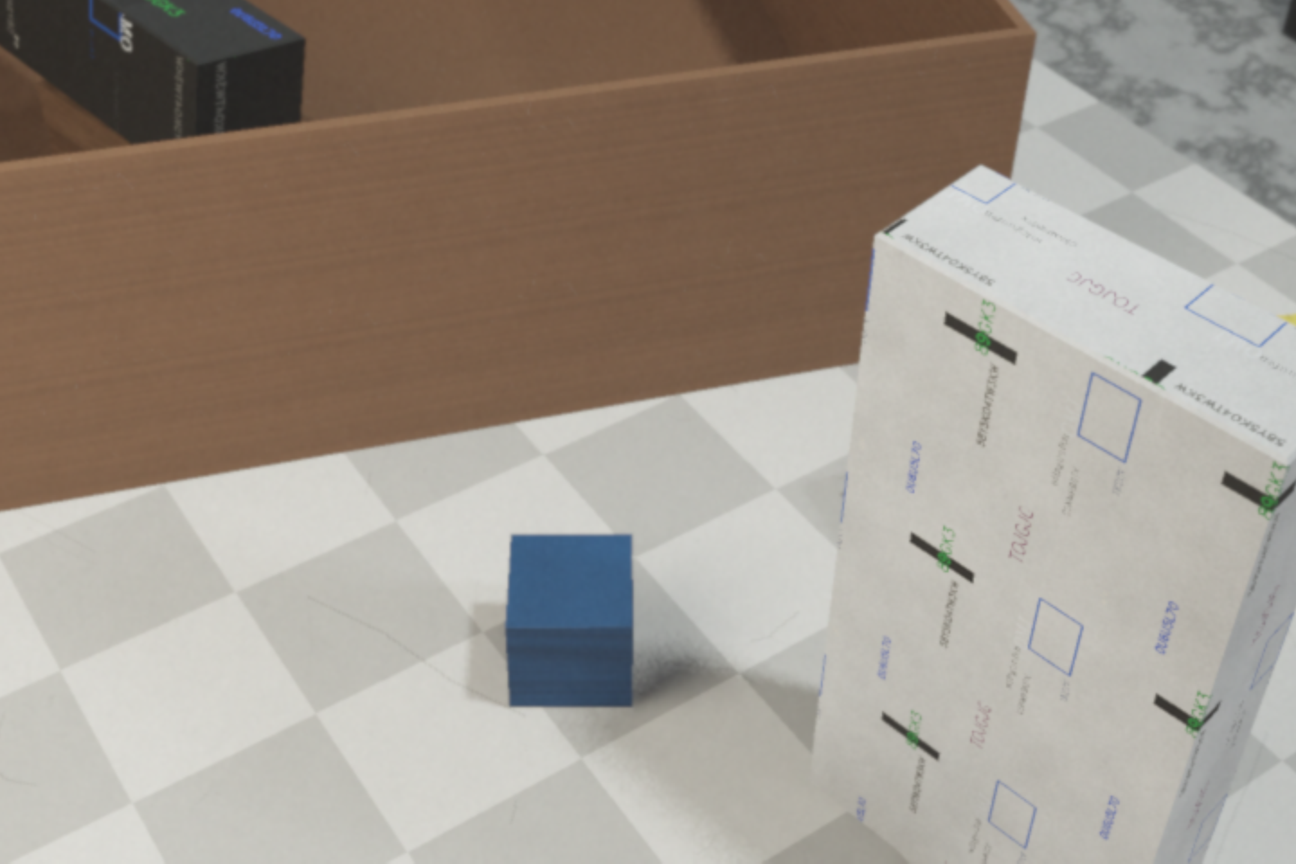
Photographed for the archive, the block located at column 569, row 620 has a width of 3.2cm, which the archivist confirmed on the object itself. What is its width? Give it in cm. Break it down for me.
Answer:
True size = 3.2 cm (from the question)
There's nothing to calculate: the width is 3.2 cm.
